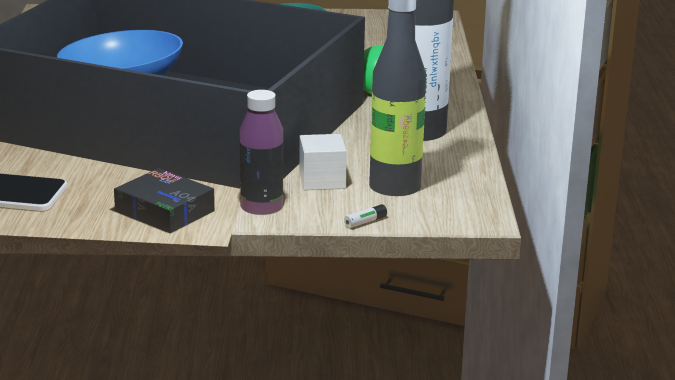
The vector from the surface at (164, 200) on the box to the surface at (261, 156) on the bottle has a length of 0.11 m.
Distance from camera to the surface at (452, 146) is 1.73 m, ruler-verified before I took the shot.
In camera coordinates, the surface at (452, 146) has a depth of 1.73 m.
